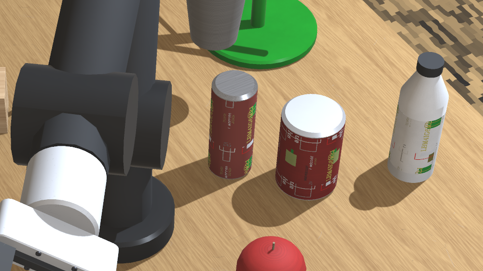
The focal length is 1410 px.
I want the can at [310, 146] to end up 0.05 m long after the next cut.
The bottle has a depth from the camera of 1.62 m.
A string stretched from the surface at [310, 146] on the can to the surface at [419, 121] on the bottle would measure 0.13 m.
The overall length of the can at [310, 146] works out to 0.13 m.
